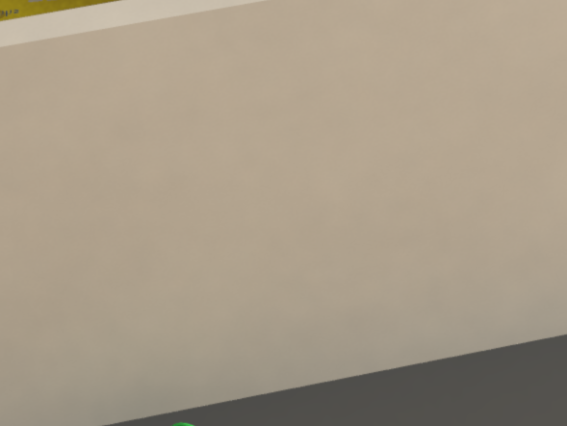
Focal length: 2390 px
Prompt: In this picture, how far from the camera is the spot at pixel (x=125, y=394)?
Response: Around 688mm

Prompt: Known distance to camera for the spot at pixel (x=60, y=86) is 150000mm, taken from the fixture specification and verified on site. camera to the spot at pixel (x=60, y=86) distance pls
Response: Roughly 577mm. The 150000mm figure must have the wrong number or unit.

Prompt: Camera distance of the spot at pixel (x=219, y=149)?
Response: Around 610mm

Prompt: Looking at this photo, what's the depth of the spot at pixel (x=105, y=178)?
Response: Around 609mm

